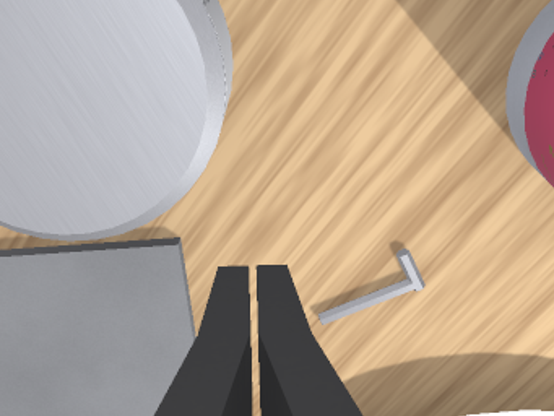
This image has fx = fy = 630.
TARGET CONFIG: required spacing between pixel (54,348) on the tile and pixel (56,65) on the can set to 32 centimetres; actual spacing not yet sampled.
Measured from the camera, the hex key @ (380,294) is 21 centimetres away.
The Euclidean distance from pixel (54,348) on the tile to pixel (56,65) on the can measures 11 centimetres.
